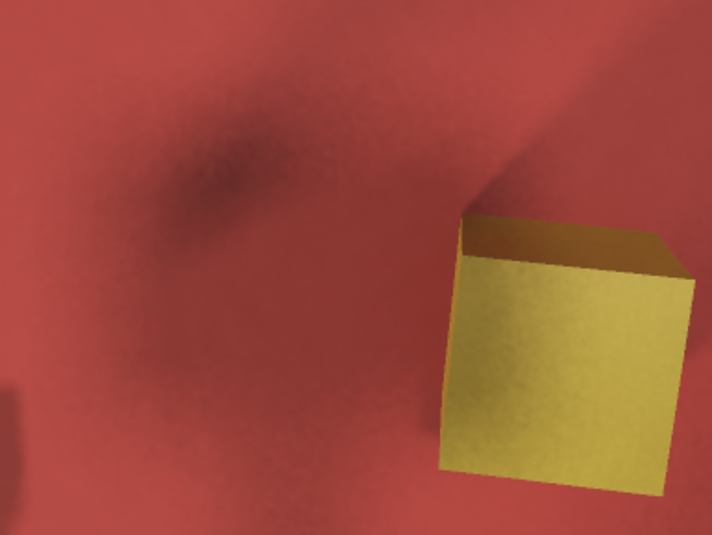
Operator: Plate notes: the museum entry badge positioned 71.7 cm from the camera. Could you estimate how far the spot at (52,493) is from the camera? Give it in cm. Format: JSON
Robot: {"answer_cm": 17.1}
